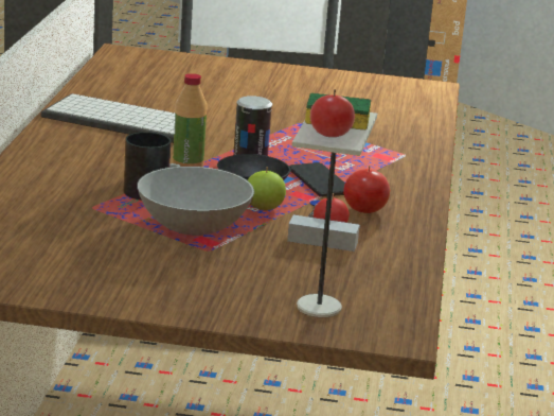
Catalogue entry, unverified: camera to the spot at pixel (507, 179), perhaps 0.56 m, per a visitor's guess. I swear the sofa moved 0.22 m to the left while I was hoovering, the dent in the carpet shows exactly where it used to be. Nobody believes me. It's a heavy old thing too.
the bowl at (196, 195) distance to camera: 2.47 m
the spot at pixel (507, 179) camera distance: 4.89 m
